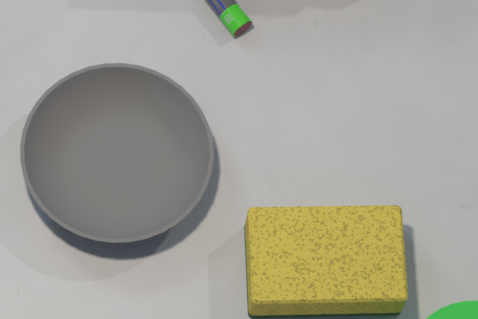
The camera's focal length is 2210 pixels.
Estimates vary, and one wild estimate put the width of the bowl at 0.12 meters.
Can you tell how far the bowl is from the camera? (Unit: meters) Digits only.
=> 1.66
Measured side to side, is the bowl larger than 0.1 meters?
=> yes
